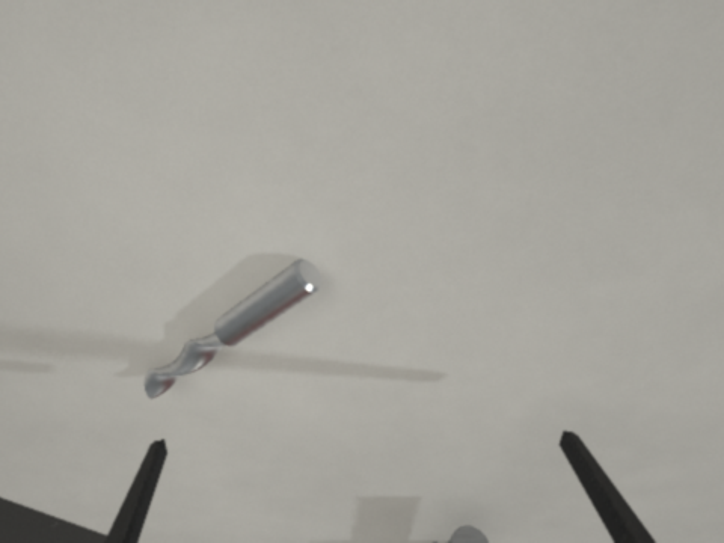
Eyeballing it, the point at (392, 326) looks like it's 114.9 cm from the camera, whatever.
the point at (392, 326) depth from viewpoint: 12.3 cm.
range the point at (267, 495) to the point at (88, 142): 17.9 cm.
